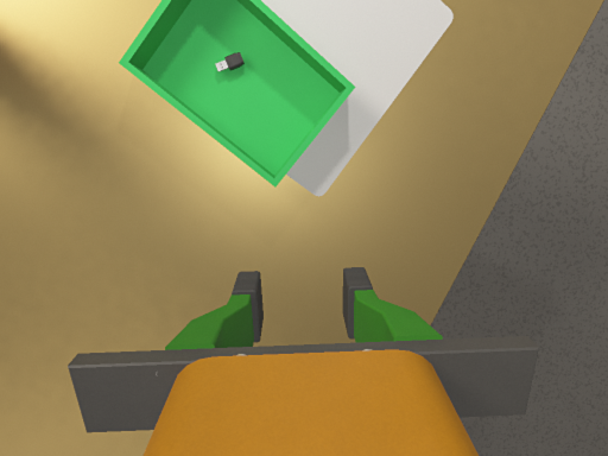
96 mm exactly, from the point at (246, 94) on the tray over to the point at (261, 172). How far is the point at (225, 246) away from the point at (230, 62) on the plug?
212 mm
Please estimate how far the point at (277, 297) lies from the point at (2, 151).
357 mm
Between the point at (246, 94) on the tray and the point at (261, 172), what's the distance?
96 mm
